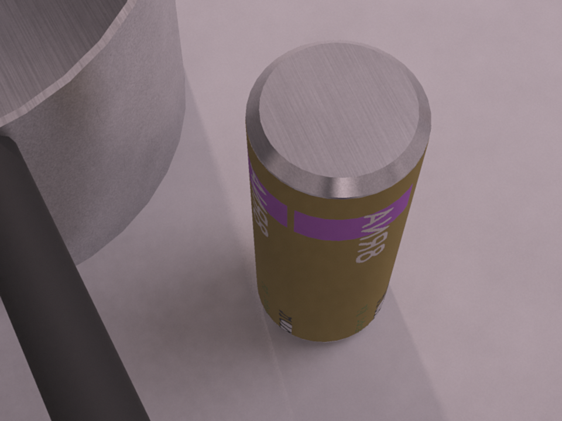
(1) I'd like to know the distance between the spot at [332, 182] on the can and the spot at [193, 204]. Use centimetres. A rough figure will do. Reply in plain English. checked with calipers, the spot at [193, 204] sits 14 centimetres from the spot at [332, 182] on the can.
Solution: It comes to 14 centimetres.
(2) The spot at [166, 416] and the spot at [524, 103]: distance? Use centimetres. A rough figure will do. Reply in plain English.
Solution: Straight line: 19 centimetres.
